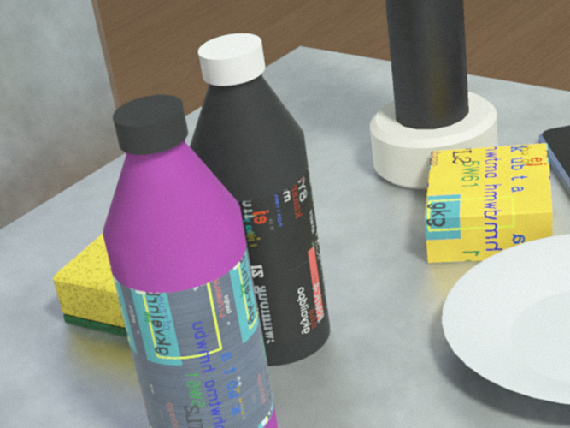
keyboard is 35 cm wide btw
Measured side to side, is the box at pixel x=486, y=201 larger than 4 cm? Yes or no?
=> yes
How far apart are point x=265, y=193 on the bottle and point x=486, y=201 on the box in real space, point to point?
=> ~16 cm
